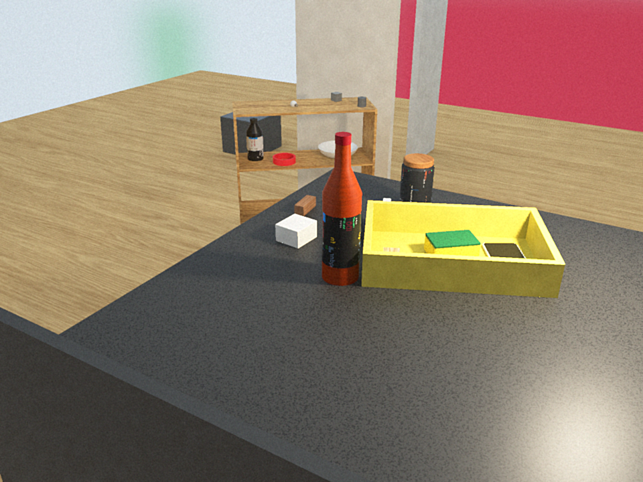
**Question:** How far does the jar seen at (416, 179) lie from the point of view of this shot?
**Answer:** The depth of the jar seen at (416, 179) is 144 cm.

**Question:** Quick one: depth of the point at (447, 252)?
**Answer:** Seen from the camera, the point at (447, 252) lies at a depth of 126 cm.

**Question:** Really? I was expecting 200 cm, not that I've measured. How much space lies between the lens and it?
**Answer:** Seen from the camera, the point at (447, 252) lies at a depth of 126 cm.

